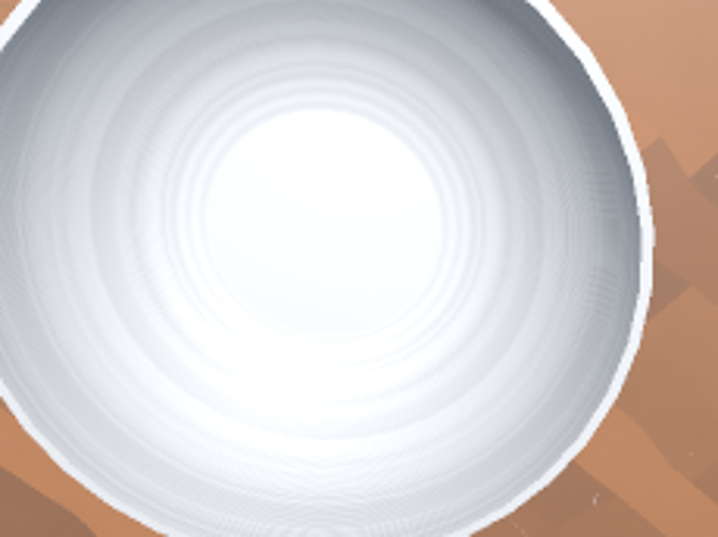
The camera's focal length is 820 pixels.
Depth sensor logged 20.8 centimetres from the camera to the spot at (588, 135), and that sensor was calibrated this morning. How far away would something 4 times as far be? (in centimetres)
83.2 centimetres
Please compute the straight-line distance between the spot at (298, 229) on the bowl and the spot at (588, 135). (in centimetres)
9.5 centimetres
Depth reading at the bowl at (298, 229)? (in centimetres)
25.9 centimetres
